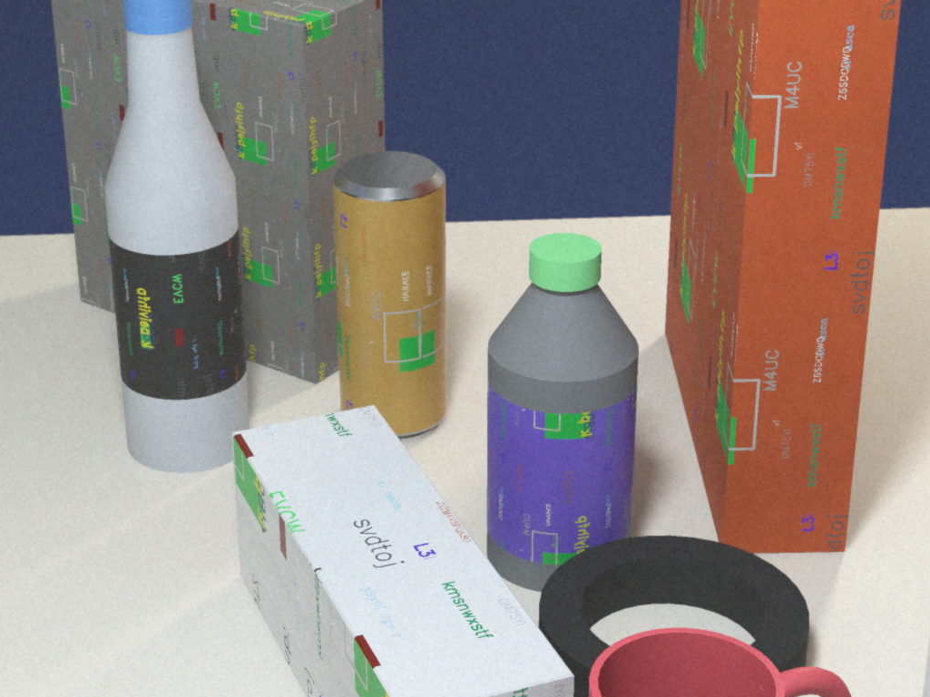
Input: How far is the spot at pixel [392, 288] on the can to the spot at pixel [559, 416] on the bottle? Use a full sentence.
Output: The direct distance between the spot at pixel [392, 288] on the can and the spot at pixel [559, 416] on the bottle works out to 14.9cm.
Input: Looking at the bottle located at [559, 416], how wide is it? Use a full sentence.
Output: Measured across, the bottle located at [559, 416] comes to 6.2cm.
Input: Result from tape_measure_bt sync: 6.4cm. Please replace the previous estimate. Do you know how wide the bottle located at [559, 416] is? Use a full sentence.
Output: The bottle located at [559, 416] measures 6.4cm across.
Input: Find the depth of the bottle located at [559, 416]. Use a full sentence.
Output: Seen from the camera, the bottle located at [559, 416] lies at a depth of 88.1cm.
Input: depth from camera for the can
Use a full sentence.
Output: Measured from the camera, the can is 100.1cm away.
